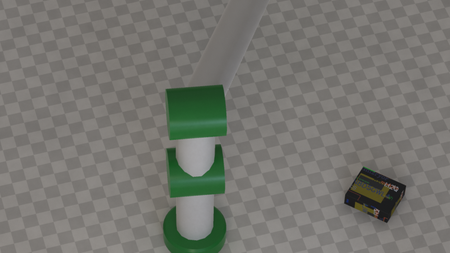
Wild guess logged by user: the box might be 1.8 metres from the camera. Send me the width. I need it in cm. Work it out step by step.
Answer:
Distance from the camera ≈ 318.6 cm
Edges: (352, 183), (397, 204)
Size in pixels = √((397 − 352)² + (204 − 183)²) = 50 px
Focal length ≈ 1810 px
True size = distance from the camera × size in pixels / focal length = 318.6 × 50 / 1810 = 8.8 cm
